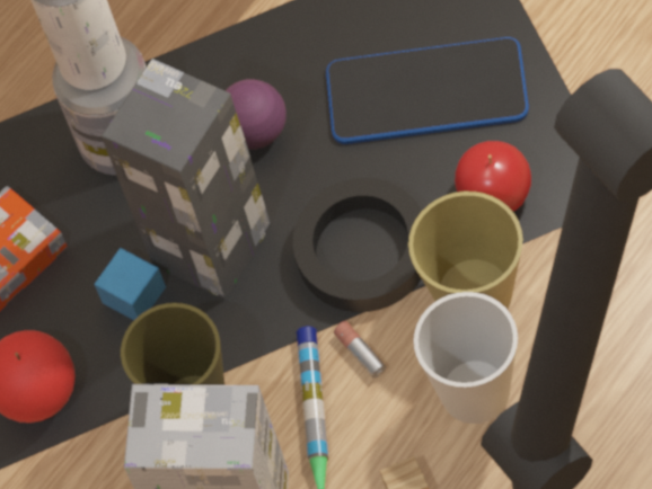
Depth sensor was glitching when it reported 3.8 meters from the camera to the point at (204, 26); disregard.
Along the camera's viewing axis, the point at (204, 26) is 3.26 meters out.
